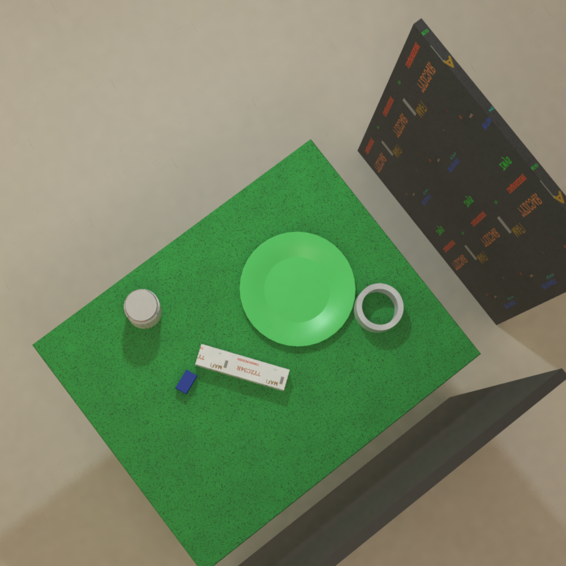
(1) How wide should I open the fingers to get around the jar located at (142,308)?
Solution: ~0.07 meters
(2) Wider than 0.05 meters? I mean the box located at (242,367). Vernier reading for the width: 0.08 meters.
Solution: Yep
